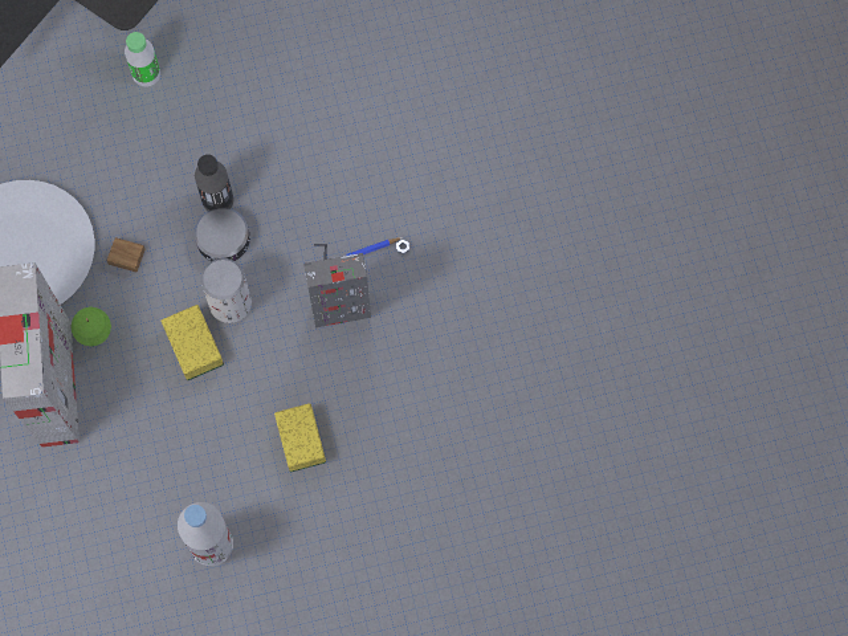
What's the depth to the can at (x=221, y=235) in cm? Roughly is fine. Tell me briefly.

I'd estimate 291 centimetres.

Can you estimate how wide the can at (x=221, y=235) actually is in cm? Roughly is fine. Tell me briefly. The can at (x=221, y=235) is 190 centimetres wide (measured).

Roughly 8 centimetres. The 190 centimetres figure must have the wrong number or unit.

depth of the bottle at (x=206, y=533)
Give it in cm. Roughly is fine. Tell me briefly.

That's 262 centimetres.

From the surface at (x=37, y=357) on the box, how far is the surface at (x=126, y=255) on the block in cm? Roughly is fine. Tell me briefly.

Somewhere around 36 centimetres.

